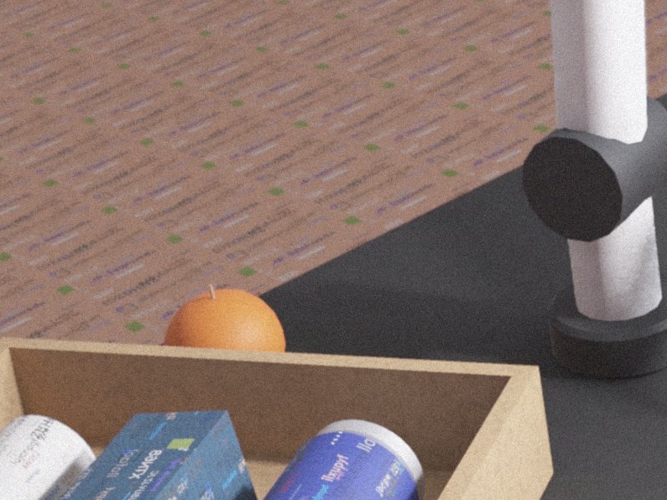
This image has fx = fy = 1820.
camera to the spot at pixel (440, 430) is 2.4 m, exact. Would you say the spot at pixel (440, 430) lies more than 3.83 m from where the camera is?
no

